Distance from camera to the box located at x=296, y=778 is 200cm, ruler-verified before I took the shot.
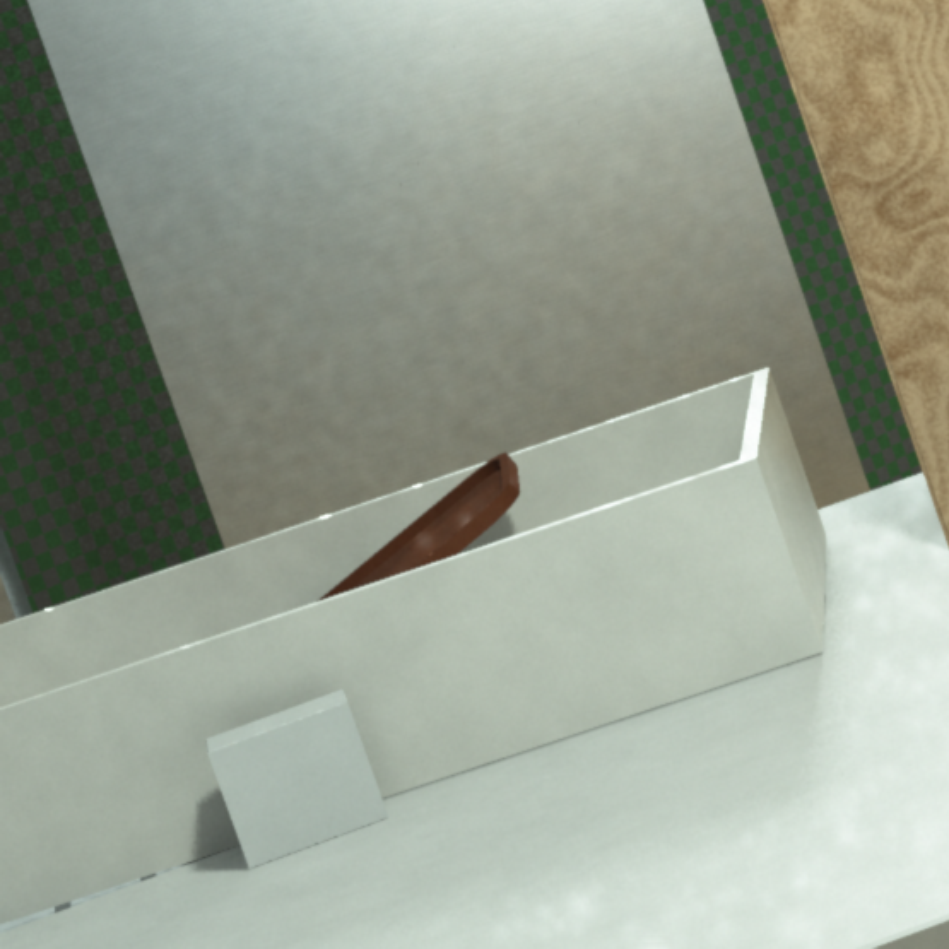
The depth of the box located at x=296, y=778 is 200cm.
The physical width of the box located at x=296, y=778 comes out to 7cm.
